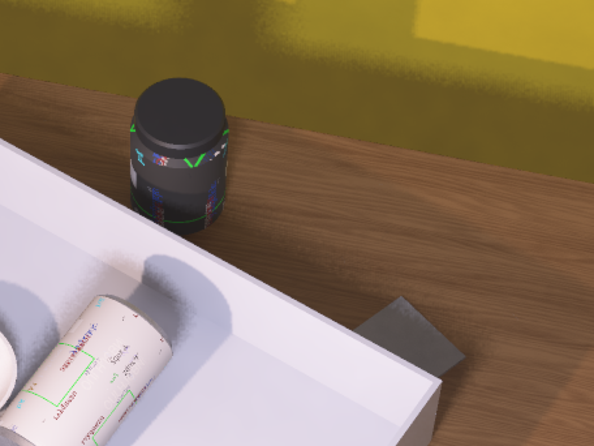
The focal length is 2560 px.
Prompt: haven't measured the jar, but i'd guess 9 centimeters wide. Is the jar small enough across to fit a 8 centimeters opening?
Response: yes

